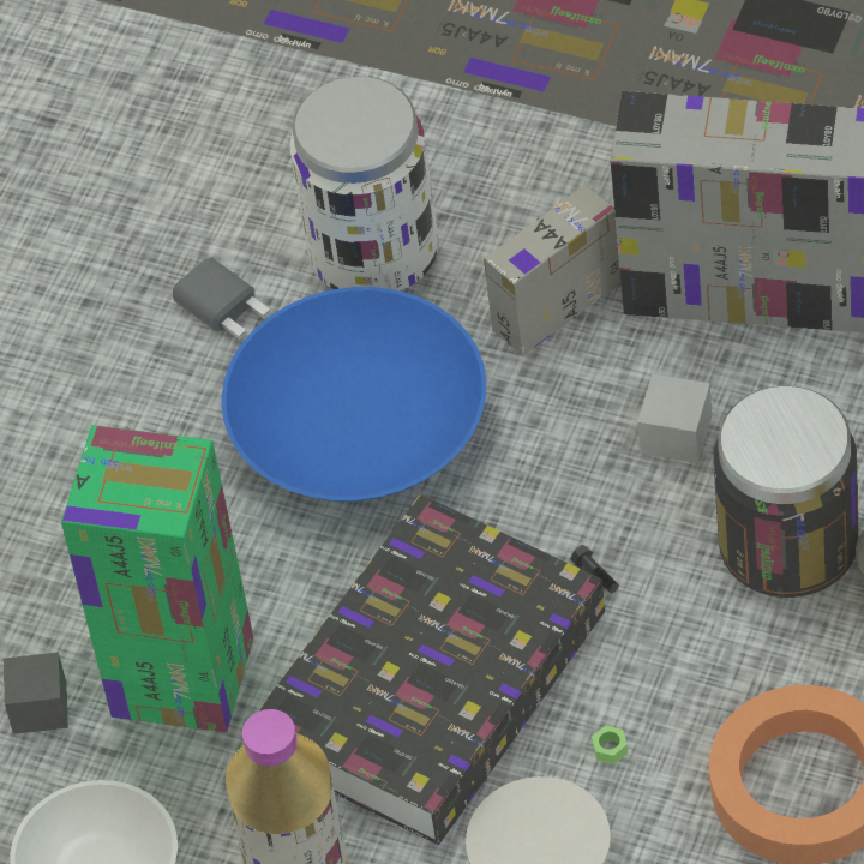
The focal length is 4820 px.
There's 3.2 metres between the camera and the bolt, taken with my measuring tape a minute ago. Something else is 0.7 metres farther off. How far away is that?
3.9 metres.
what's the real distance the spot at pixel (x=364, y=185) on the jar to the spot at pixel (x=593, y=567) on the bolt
0.3 metres.
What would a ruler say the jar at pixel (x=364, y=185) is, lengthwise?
0.15 metres.
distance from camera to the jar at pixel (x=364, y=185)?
3.25 metres.
